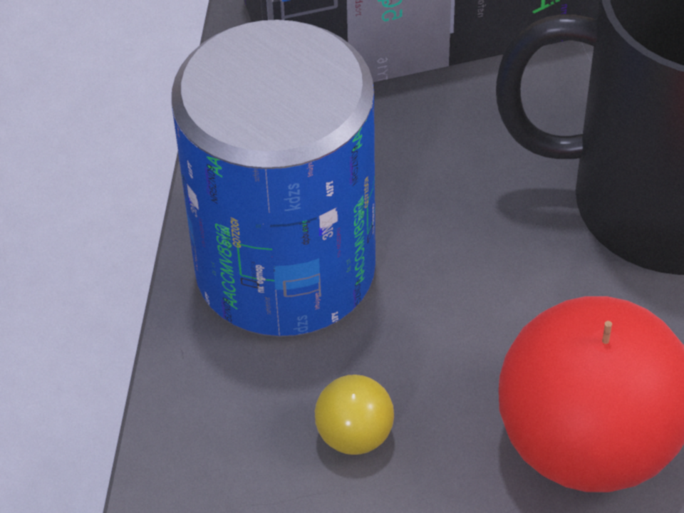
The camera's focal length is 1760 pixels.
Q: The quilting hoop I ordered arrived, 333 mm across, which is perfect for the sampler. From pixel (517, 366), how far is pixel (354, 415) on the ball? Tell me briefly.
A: The distance is about 64 mm.
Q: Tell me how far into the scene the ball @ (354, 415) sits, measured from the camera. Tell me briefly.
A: 647 mm or so.
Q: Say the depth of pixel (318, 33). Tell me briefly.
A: It's roughly 654 mm from the lens.
